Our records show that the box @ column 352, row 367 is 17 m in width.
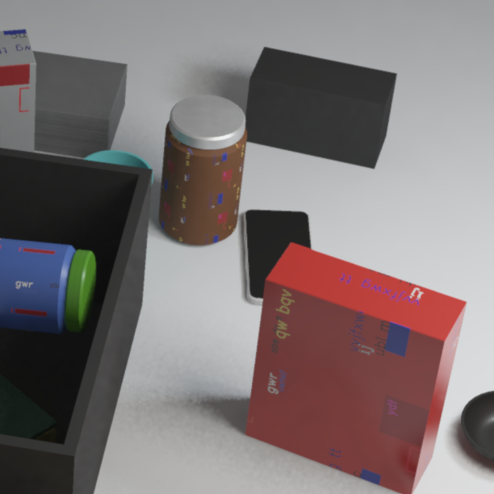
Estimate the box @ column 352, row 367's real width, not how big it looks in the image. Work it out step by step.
17 m can't be right, so I'll go by the picture.
Depth ≈ 176.1 cm
Edges: (258, 338), (444, 401)
Span in pixels = √((444 - 258)² + (401 - 338)²) = 196 px
Focal length ≈ 2010 px
Physical span = depth × span in pixels / focal length = 176.1 × 196 / 2010 = 17.2 cm
